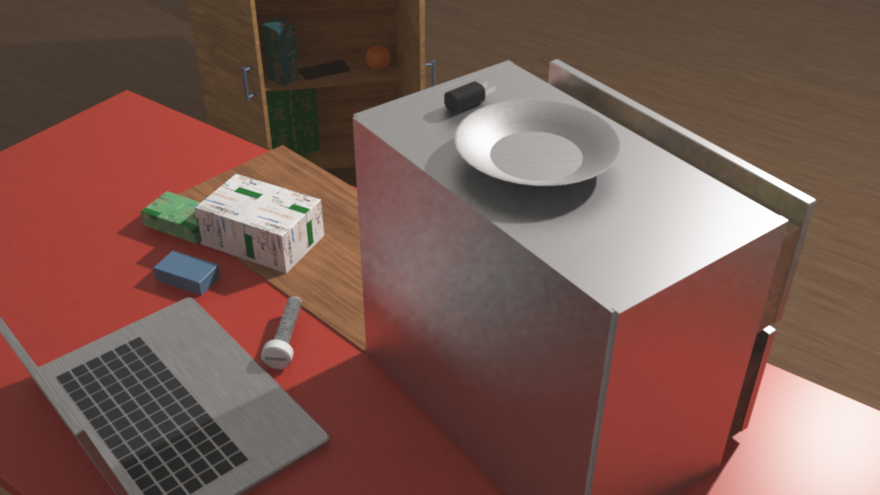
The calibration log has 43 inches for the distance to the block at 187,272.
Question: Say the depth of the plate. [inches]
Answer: 31.7 inches

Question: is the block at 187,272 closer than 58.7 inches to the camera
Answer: Yes

